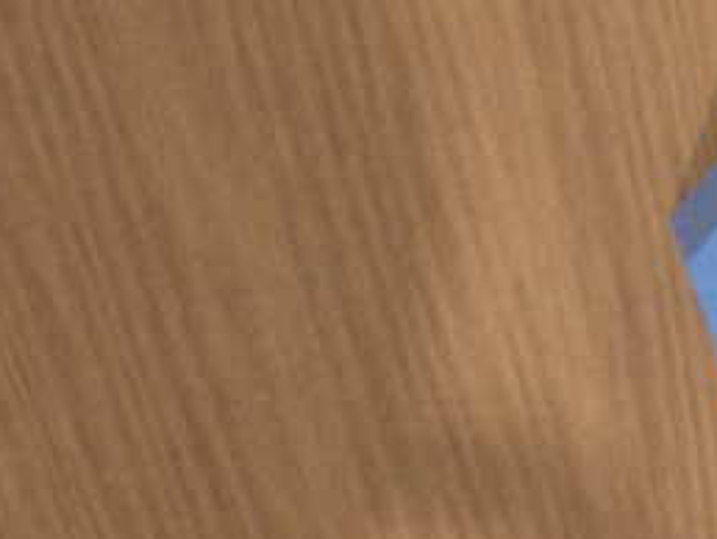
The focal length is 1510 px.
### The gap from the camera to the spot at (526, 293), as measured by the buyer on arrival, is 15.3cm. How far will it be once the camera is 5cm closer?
That comes to 10.3cm.

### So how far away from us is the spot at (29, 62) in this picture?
It's 14.9cm away.

